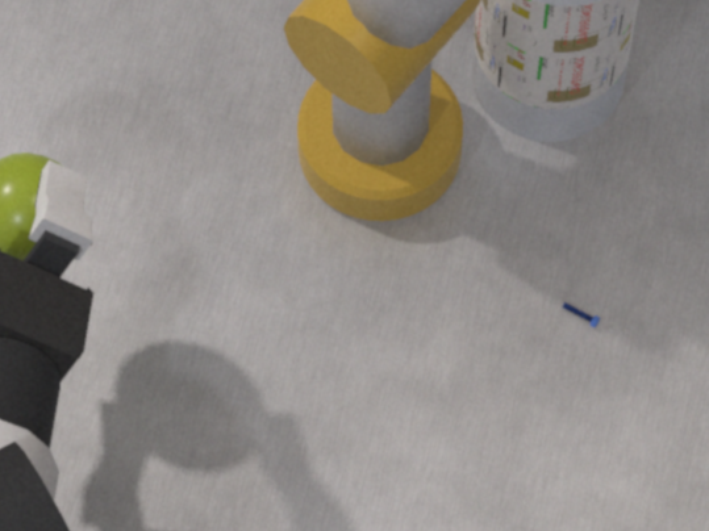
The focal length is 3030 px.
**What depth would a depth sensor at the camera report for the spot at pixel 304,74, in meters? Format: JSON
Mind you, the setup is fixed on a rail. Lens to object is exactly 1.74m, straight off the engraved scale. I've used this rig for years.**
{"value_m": 1.74}

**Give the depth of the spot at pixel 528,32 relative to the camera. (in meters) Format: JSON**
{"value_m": 1.61}

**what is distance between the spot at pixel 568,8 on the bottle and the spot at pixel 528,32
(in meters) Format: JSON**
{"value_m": 0.04}

